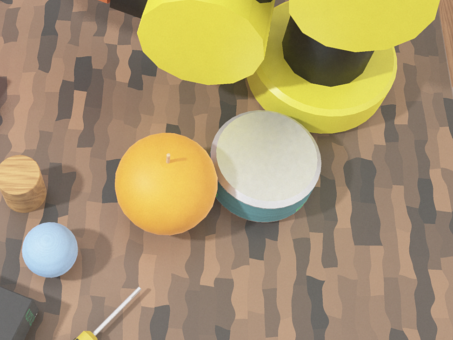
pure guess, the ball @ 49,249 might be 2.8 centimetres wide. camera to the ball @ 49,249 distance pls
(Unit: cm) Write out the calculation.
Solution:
Real size ≈ 3.8 cm
Opposite edges: (30, 230), (69, 269)
Size in pixels = √((69 - 30)² + (269 - 230)²) = 55 px
Focal length ≈ 640 px
Distance from the camera = focal length · real size / size in pixels = 640 · 3.8 / 55 = 44.2 cm
